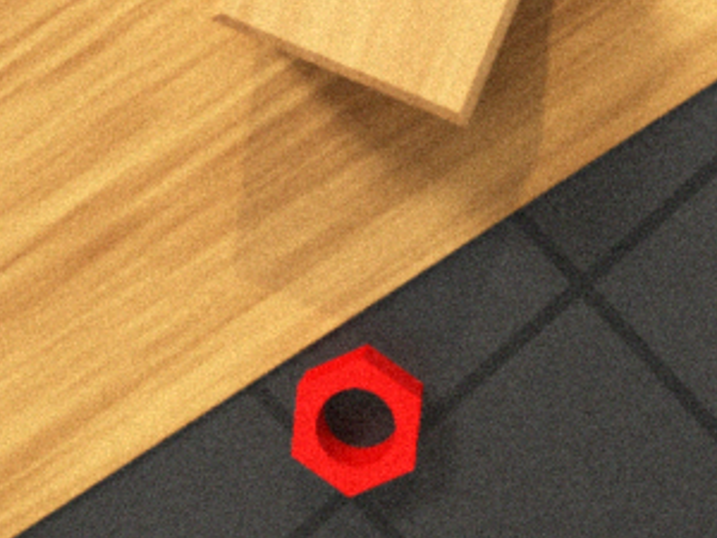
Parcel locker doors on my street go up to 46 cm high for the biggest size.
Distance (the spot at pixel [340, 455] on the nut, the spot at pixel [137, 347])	4 cm
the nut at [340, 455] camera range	21 cm
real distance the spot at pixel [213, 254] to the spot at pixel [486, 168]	5 cm
